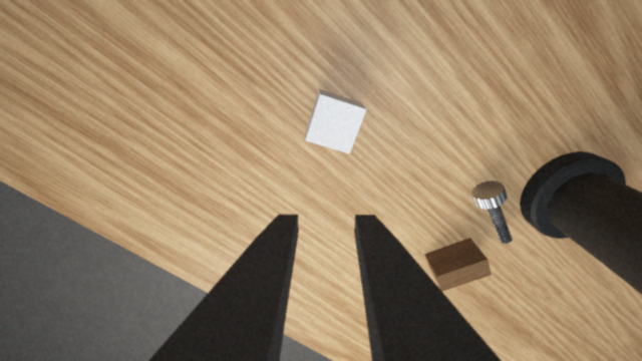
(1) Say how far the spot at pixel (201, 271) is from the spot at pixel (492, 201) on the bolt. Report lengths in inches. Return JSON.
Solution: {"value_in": 12.1}
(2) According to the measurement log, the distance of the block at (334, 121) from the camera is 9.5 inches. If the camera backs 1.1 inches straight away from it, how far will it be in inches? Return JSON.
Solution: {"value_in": 10.6}
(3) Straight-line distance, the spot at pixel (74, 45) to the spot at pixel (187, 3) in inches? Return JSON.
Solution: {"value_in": 3.8}
